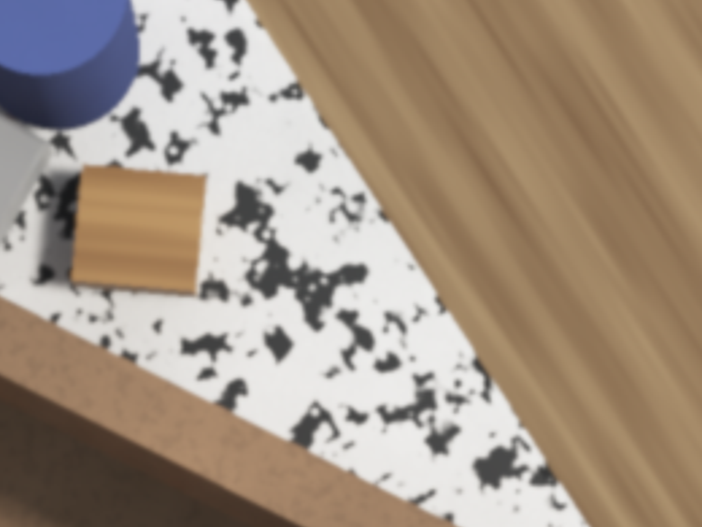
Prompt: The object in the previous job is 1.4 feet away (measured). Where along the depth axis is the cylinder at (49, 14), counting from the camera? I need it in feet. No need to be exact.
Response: approx. 4 feet

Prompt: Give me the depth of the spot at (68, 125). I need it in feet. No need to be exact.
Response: approx. 5 feet

